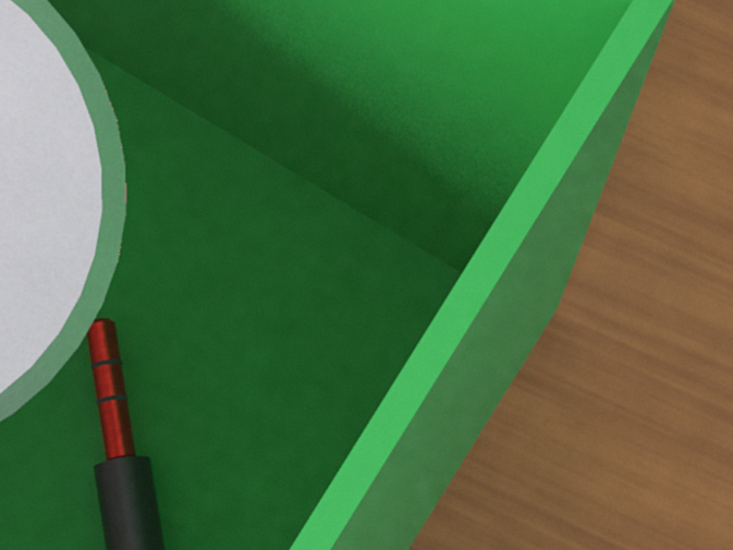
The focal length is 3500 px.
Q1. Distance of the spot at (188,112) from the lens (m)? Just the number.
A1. 0.73

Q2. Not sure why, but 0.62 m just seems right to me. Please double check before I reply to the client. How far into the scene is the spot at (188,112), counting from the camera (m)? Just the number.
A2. 0.73

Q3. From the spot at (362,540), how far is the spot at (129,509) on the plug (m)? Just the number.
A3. 0.16

